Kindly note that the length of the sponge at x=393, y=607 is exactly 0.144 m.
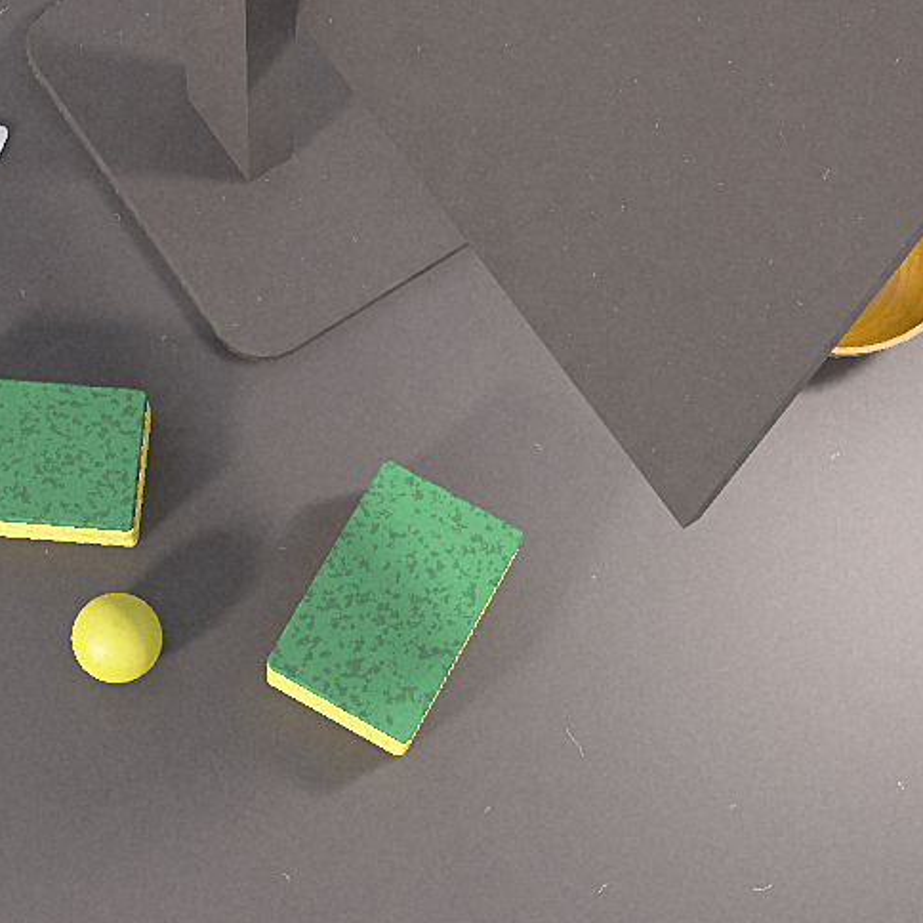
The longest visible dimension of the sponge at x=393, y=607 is 0.144 m.
